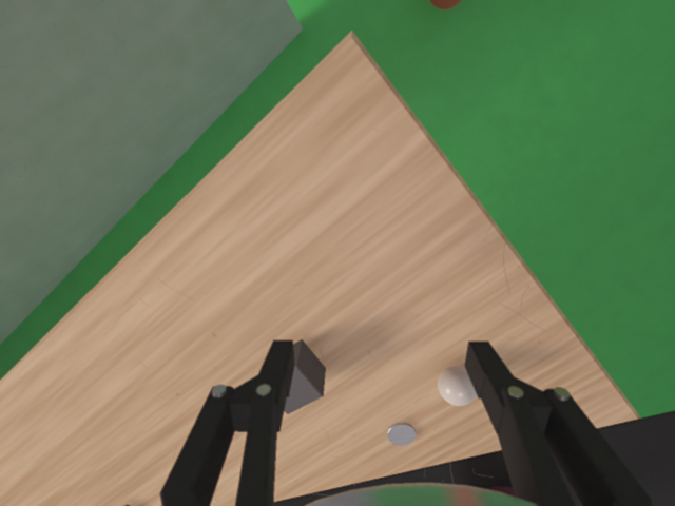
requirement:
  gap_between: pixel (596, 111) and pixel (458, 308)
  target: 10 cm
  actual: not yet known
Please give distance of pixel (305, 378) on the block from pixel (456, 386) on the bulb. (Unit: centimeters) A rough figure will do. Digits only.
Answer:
8
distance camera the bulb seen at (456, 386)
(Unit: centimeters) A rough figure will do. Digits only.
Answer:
20
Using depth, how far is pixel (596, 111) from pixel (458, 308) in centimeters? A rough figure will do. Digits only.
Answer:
99
